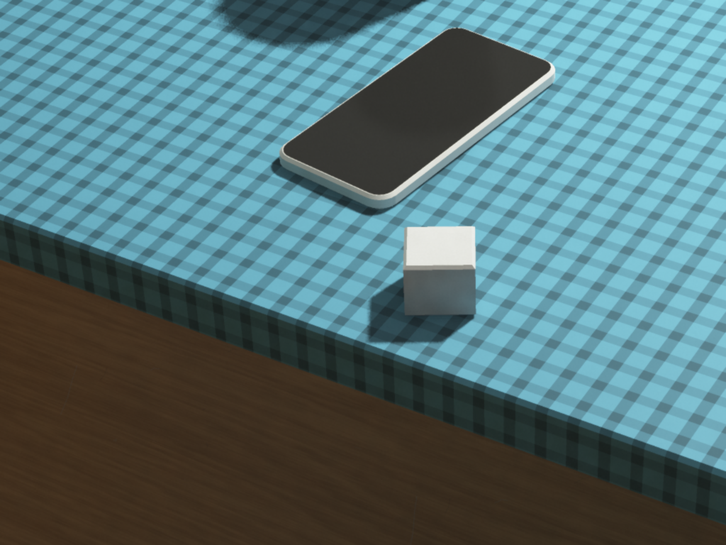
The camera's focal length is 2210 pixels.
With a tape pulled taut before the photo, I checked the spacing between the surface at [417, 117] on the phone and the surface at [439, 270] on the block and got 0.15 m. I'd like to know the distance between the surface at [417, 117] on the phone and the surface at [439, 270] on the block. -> 0.15 m
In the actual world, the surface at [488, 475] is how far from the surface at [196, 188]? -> 0.867 m
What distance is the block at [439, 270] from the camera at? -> 0.986 m
